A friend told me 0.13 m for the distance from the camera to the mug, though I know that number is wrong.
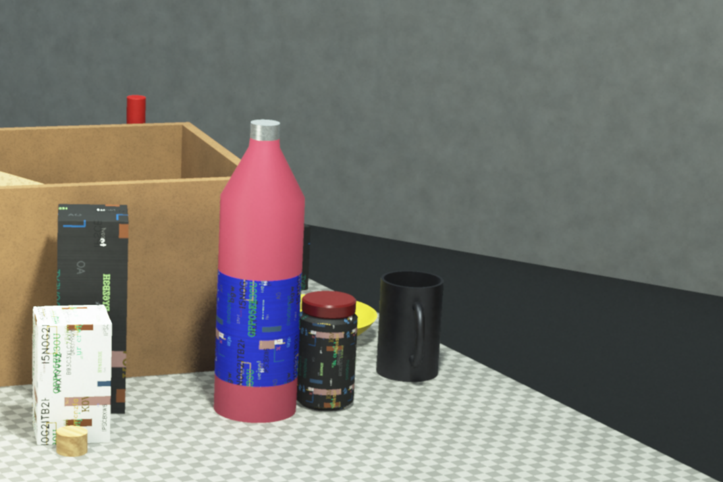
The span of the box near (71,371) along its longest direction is 0.12 m.
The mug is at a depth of 2.26 m.
